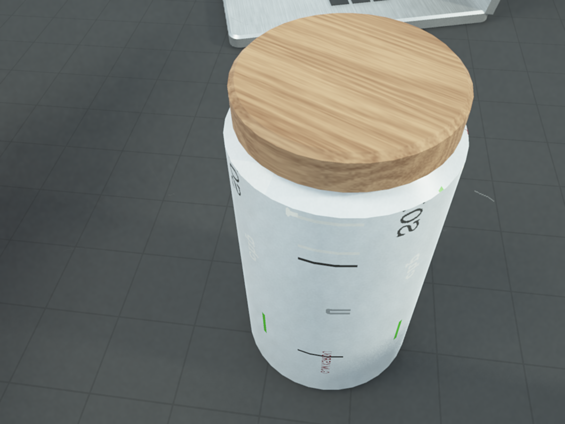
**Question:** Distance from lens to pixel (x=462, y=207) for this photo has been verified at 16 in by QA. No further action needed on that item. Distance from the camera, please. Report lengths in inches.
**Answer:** 16 in

